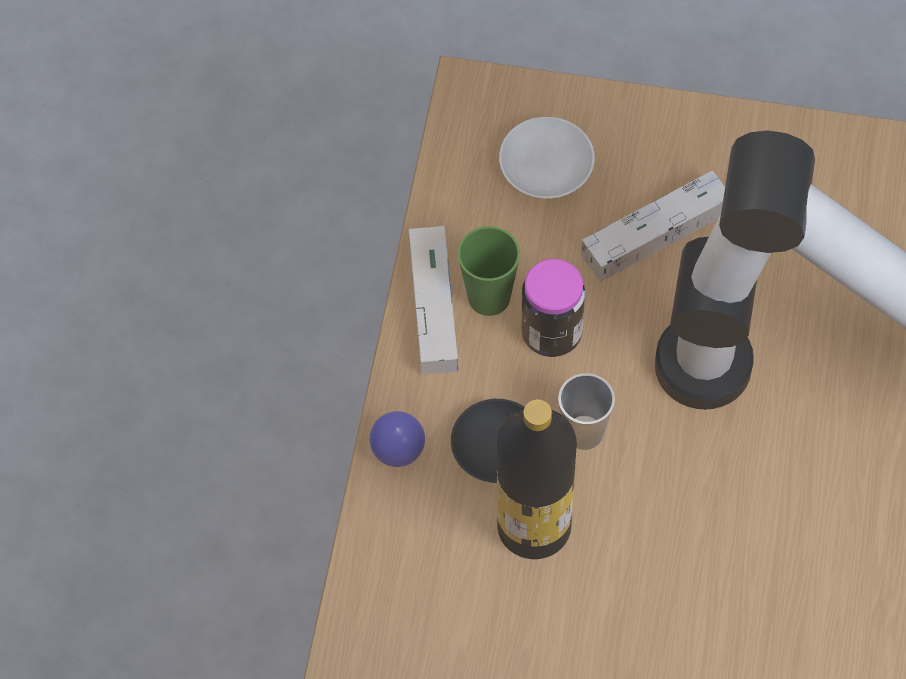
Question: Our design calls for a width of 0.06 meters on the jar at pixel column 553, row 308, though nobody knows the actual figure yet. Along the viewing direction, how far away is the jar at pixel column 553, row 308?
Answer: Around 2.89 meters.

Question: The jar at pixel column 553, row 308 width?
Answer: It measures about 0.07 meters.

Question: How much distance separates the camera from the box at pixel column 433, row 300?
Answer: Depth: 2.99 meters.

